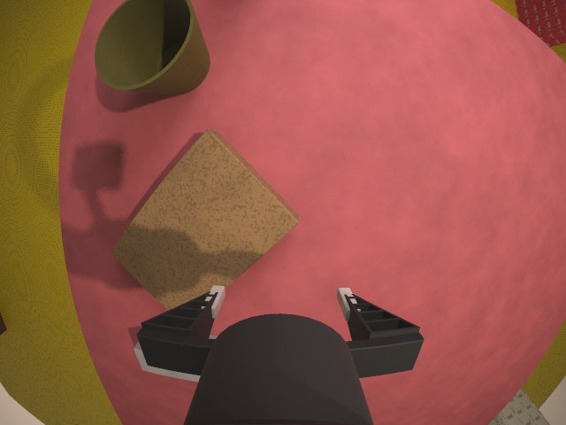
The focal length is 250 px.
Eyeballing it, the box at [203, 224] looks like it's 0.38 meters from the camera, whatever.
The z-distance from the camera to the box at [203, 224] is 0.225 meters.
